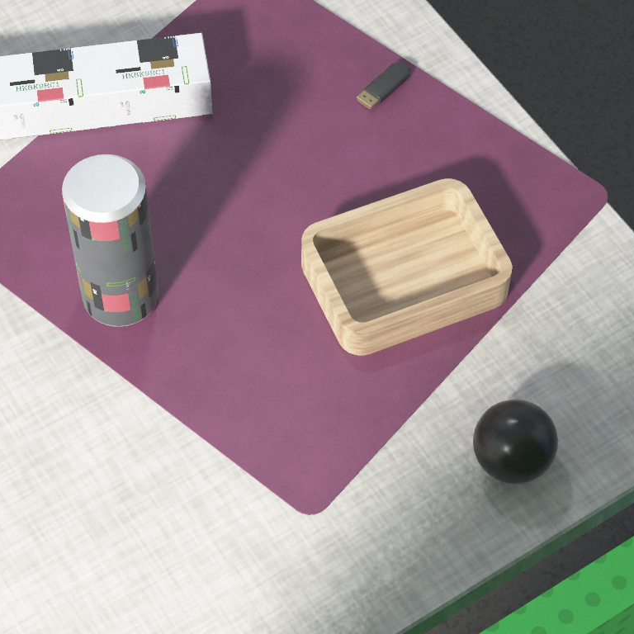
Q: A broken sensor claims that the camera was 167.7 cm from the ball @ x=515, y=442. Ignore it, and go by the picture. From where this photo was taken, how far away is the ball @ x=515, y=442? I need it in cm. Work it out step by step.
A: True size ≈ 5.4 cm
Opposite edges: (473, 441), (557, 441)
Size in pixels = 557 - 473 = 84 px
Focal length ≈ 1760 px
Distance = focal length · true size / size in pixels = 1760 · 5.4 / 84 = 113.1 cm
